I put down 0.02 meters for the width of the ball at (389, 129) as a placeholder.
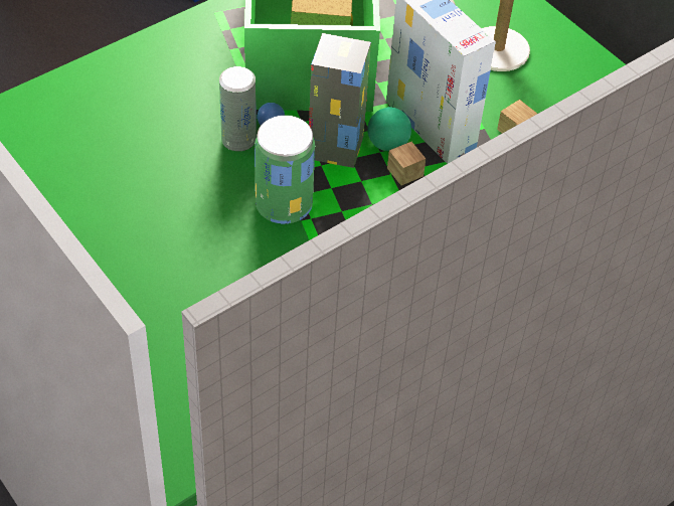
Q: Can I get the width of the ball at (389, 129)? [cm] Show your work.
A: Depth ≈ 197.9 cm
Opposite edges: (369, 136), (409, 120)
Apparent size = √((409 - 369)² + (136 - 120)²) = 43 px
Focal length ≈ 1320 px
Actual size = depth × apparent size / focal length = 197.9 × 43 / 1320 = 6.4 cm
